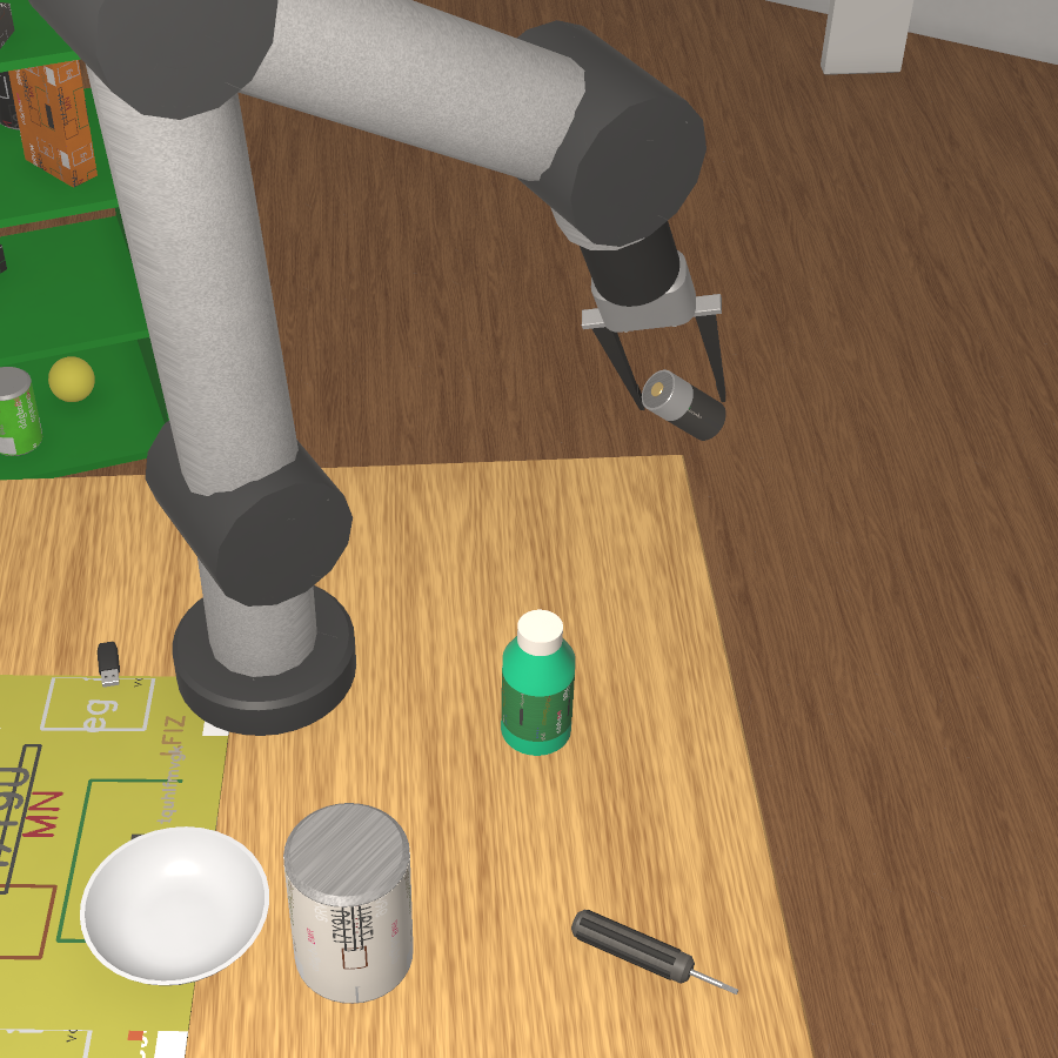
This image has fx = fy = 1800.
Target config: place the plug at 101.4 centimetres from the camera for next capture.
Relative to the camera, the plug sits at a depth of 129.4 centimetres.
